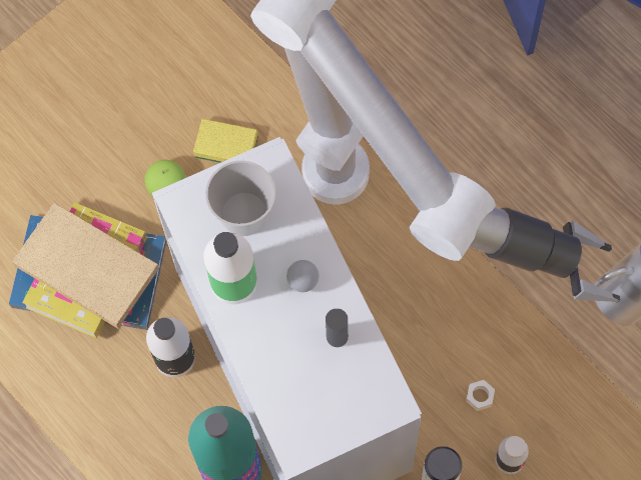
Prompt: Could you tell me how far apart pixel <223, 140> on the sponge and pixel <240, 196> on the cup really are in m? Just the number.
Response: 0.39

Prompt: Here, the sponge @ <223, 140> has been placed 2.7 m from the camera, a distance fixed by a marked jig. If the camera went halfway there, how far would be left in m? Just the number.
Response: 1.35

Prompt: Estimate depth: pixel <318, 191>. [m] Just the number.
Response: 2.66

